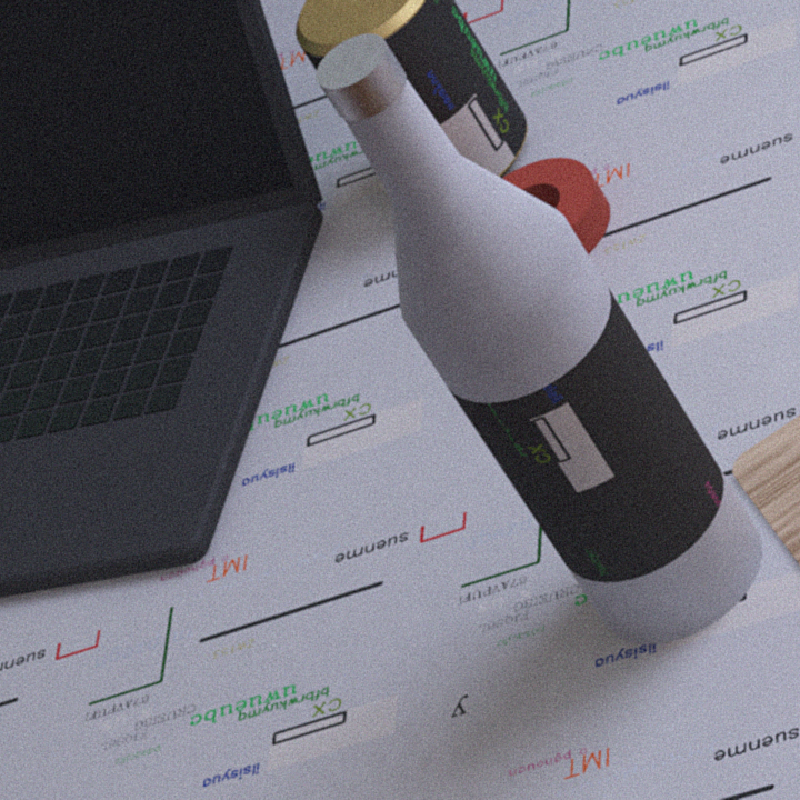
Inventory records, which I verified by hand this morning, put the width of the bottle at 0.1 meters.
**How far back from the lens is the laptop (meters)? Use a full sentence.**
The laptop is at a depth of 2.82 meters.

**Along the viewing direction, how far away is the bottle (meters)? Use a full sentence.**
The bottle has a depth from the camera of 2.19 meters.

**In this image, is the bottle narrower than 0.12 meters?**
yes

